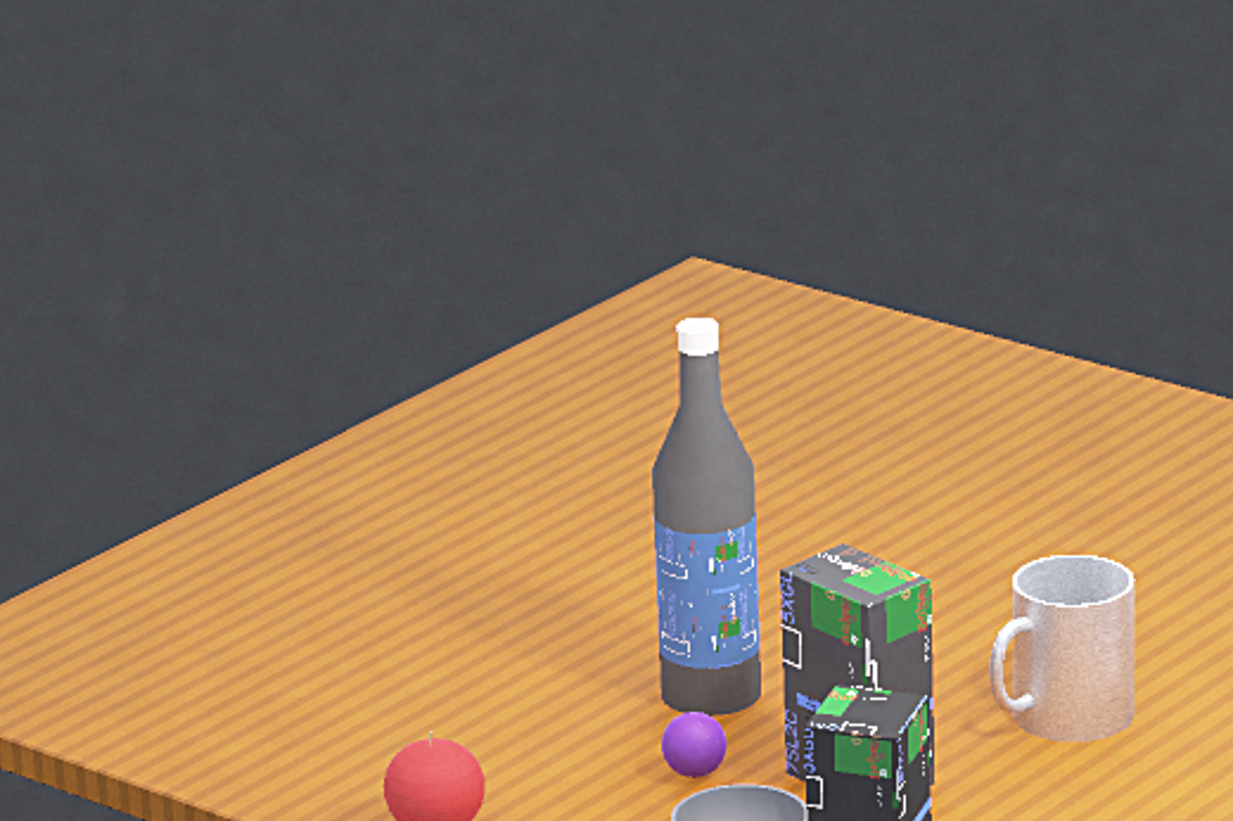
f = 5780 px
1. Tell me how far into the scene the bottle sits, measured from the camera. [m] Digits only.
4.28
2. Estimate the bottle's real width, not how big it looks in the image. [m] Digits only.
0.07
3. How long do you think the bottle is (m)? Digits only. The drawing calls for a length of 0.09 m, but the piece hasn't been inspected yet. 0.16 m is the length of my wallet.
0.31
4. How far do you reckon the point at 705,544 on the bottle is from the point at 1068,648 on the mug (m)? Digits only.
0.28
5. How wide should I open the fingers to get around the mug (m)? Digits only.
0.11
